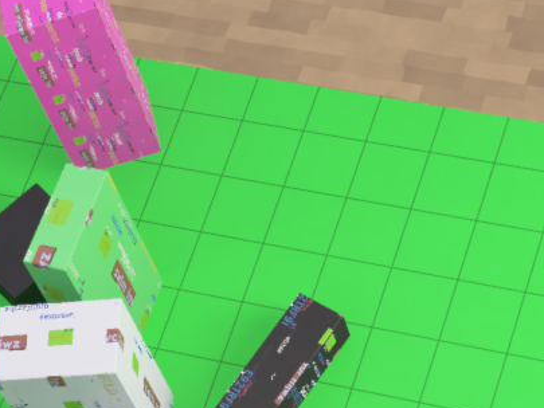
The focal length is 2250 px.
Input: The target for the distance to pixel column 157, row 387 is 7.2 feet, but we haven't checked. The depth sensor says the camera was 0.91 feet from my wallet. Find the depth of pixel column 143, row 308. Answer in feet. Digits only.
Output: 6
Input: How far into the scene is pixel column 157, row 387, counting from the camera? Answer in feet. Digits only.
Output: 5.8
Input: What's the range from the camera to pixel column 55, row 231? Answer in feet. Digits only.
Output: 5.6
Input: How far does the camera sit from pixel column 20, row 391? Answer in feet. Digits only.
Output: 5.5
